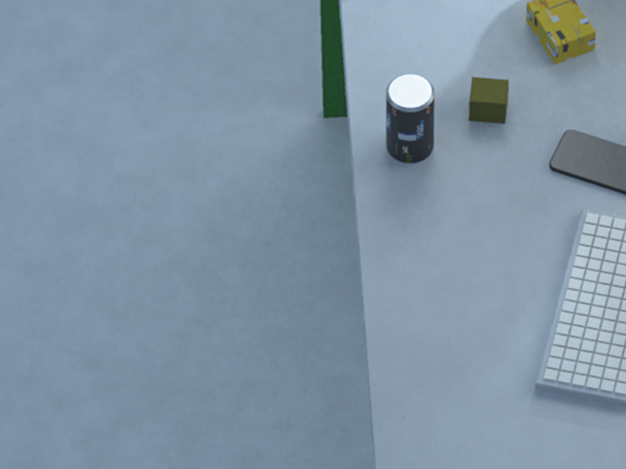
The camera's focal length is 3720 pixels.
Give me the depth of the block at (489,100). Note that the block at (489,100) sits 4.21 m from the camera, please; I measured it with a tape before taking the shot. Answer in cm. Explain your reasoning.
Distance = 421.0 cm (from the question)
So the depth is 421.0 cm.
